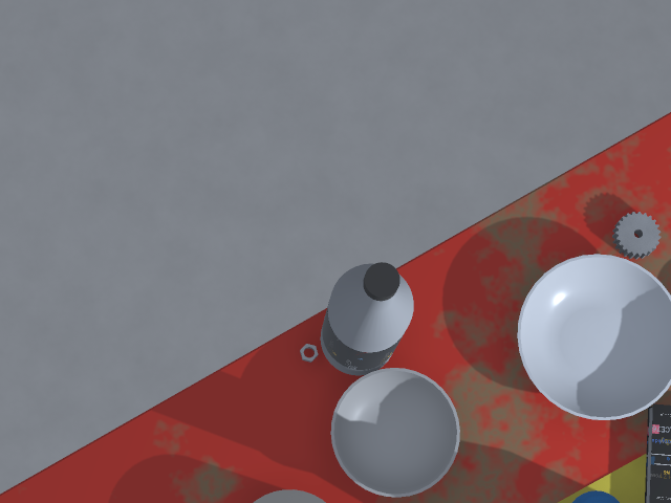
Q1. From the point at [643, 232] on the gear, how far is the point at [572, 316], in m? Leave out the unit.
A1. 0.1

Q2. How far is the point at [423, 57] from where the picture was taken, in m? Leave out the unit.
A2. 2.5

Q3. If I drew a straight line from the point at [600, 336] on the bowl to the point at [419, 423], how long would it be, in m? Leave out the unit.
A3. 0.2

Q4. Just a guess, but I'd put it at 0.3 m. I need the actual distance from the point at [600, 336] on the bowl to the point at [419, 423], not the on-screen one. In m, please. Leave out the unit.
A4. 0.2

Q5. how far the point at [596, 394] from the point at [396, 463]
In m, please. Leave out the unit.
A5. 0.2

